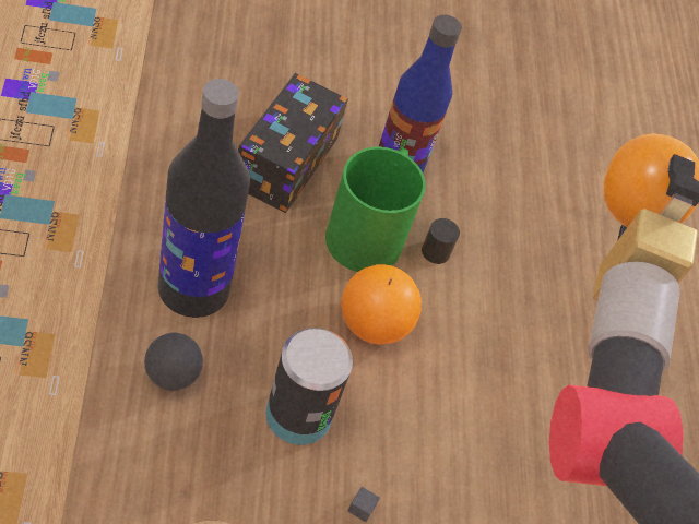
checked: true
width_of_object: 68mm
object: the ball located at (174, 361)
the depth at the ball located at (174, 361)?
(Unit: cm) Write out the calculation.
True span = 6.8 cm (as stated)
Opposite edges: (144, 361), (202, 361)
Span in pixels = 202 - 144 = 58 px
Focal length ≈ 1140 px
Distance from the camera = focal length * true span / span in pixels = 1140 * 6.8 / 58 = 133.7 cm
